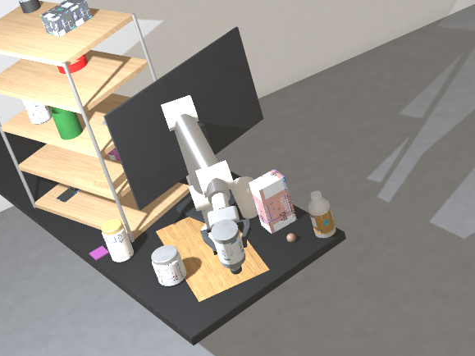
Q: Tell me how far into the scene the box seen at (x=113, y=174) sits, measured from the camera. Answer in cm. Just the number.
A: 335
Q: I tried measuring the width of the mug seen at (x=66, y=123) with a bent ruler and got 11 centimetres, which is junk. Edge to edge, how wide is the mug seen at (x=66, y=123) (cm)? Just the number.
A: 7
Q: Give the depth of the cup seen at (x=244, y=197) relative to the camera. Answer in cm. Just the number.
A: 327
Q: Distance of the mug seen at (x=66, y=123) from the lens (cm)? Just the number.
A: 331
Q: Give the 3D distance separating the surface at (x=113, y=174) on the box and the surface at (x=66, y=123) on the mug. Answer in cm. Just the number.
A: 21
